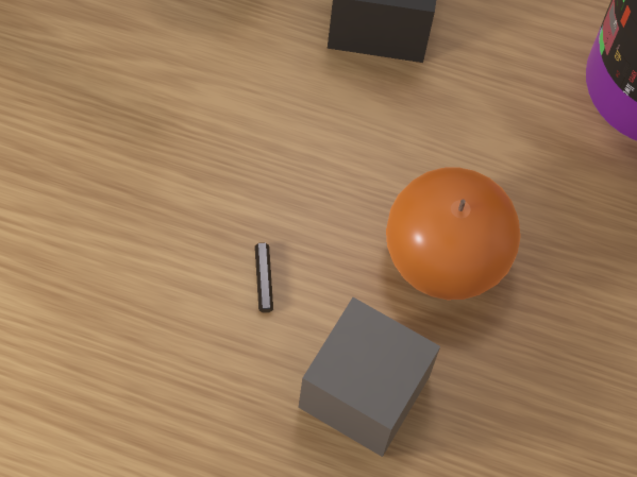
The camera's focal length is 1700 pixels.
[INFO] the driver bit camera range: 0.939 meters
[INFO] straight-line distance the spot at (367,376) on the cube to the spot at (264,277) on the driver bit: 0.098 meters
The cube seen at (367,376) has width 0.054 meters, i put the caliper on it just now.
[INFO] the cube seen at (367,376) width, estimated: 0.054 meters
